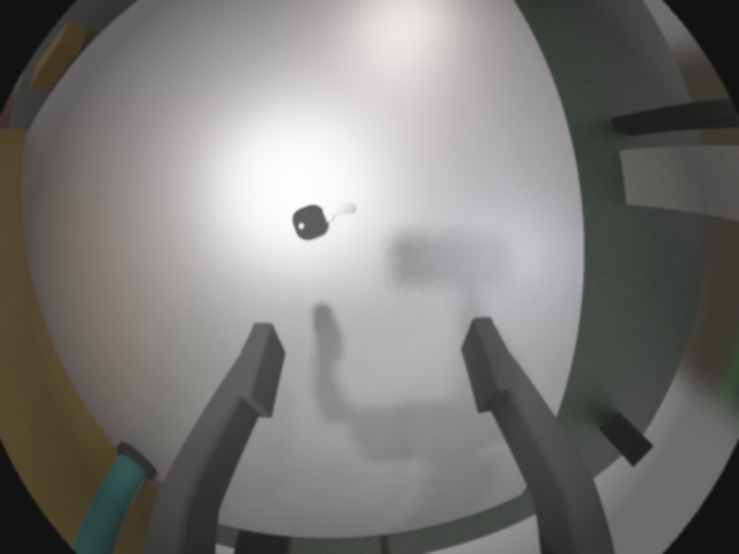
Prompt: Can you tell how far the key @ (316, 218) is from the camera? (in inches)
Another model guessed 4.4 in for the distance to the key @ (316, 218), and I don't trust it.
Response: 5.9 in

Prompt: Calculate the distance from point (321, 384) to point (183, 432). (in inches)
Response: 8.4 in

